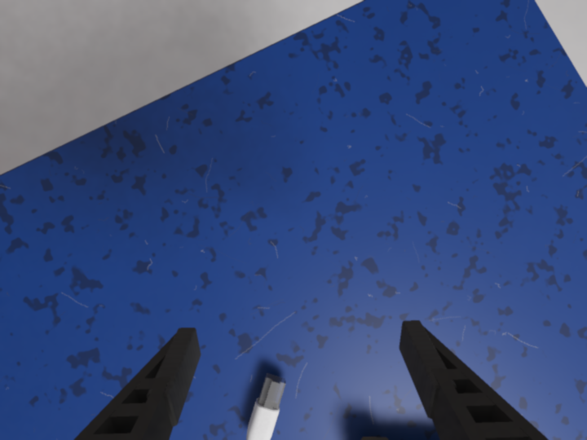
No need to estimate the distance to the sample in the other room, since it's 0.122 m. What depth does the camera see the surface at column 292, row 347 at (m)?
0.188 m
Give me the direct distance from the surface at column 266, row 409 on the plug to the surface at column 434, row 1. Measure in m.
0.279 m
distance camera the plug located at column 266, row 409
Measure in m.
0.173 m
